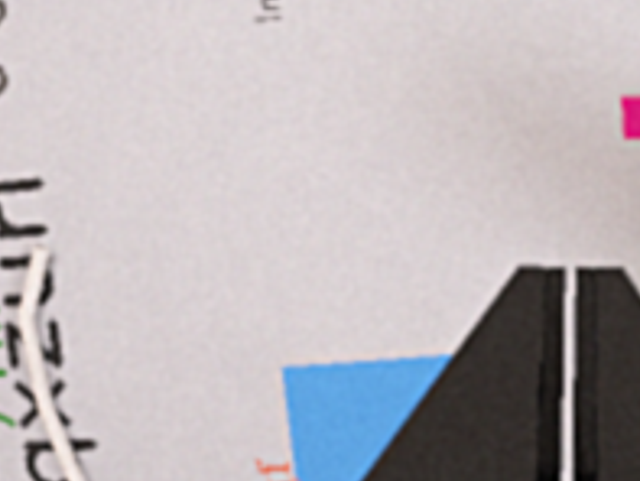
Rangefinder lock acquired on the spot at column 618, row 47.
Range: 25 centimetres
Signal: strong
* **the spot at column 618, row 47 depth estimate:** 25 centimetres
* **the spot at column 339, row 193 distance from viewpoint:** 26.1 centimetres
